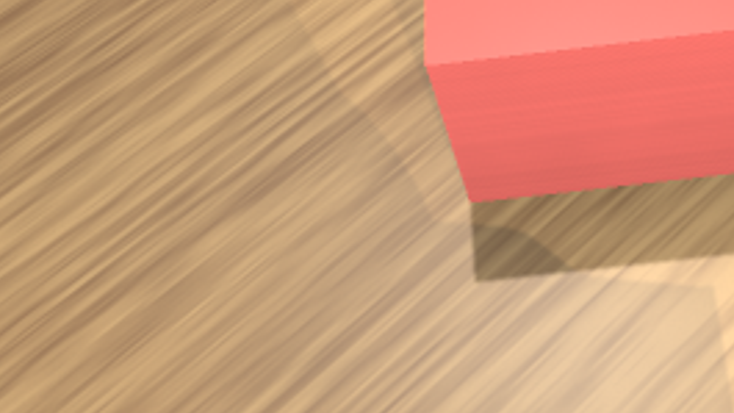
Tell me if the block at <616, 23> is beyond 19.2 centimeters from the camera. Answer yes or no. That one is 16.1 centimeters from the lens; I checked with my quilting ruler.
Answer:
No
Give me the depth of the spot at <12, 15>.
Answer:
25.4 centimeters
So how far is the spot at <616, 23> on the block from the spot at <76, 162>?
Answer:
11.7 centimeters
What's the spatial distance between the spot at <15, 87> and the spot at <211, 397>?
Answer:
8.9 centimeters
